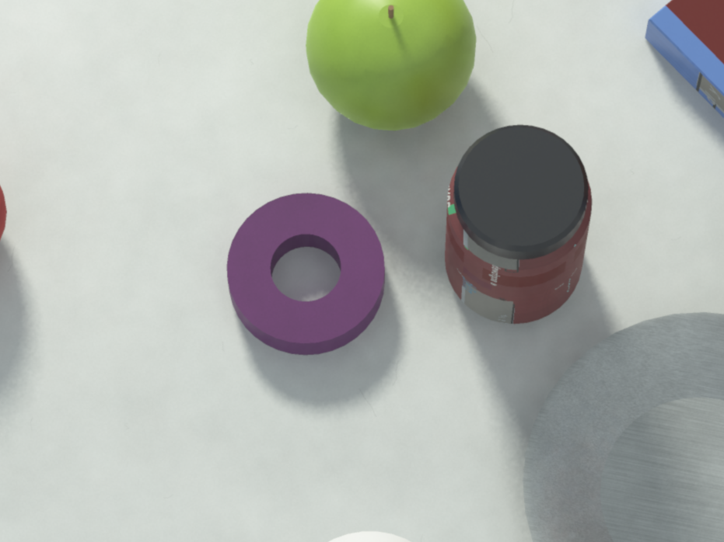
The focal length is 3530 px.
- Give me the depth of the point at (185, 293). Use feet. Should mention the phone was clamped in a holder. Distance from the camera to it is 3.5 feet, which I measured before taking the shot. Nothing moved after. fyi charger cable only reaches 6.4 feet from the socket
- 3.5 feet
